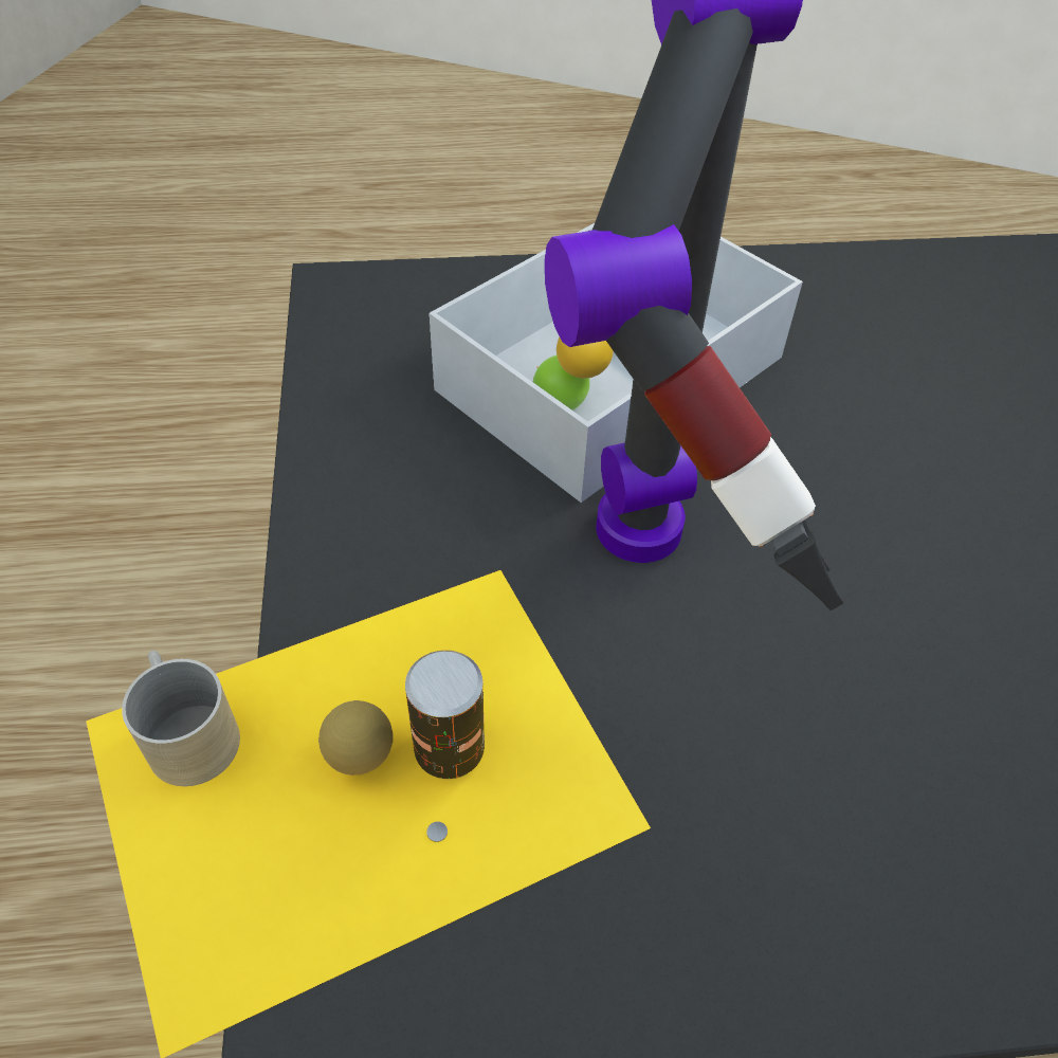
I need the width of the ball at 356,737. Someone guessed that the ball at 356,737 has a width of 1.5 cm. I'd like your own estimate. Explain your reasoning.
Depth ≈ 88.5 cm
Edges: (318, 737), (391, 737)
Size in the image = 391 − 318 = 73 px
Focal length ≈ 990 px
Physical size = depth × size in the image ÷ focal length = 88.5 × 73 ÷ 990 = 6.5 cm
